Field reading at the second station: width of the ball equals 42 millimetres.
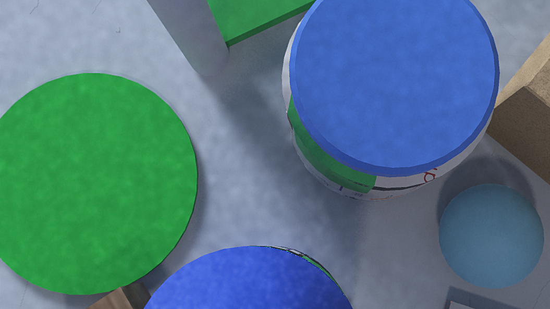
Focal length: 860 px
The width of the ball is 42 millimetres.
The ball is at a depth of 339 millimetres.
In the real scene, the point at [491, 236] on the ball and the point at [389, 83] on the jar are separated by 97 millimetres, point to point.
